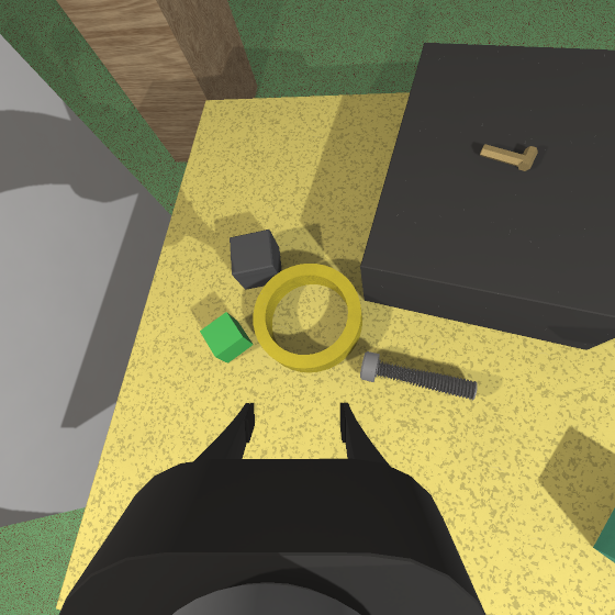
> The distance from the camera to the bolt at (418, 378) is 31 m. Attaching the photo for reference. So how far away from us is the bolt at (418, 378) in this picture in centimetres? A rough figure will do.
It looks closer to 31 cm, so I'd double-check that 31 m.
